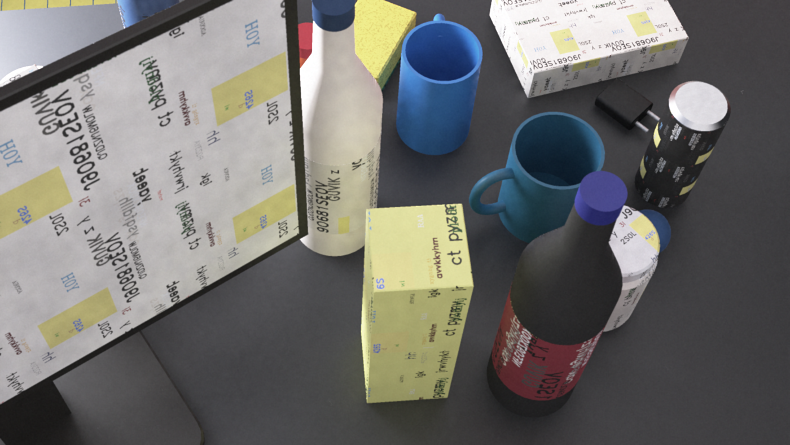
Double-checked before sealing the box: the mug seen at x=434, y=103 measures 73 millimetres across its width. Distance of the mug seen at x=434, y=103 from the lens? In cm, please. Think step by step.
Real size = 7.3 cm, as given
Edge pixels: (399, 78), (475, 91)
Size in the image = sqrt((475 - 399)**2 + (91 - 78)**2) = 77 px
Focal length ~ 1090 px
Distance = focal length * real size / size in the image = 1090 * 7.3 / 77 = 103.3 cm
